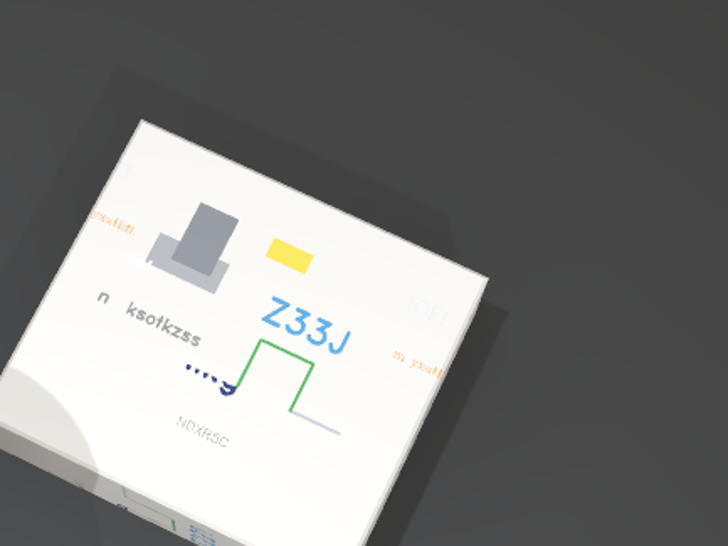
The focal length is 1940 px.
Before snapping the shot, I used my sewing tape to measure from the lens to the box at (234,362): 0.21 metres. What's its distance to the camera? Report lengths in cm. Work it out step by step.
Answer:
Distance from the camera ≈ 21.0 cm, as given
Answer: 21.0 cm
